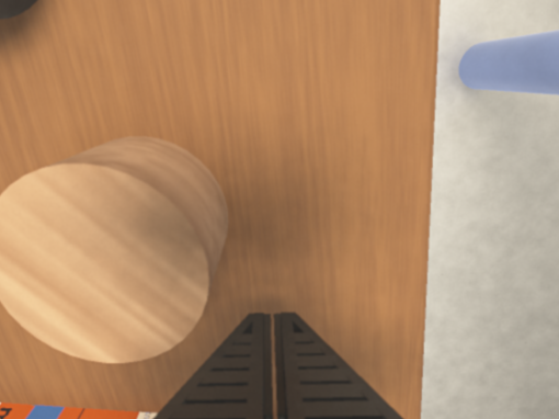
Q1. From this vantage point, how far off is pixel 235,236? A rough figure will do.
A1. 11 centimetres

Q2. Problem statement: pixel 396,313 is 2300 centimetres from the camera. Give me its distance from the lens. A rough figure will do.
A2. Roughly 12 centimetres. The 2300 centimetres figure must have the wrong number or unit.

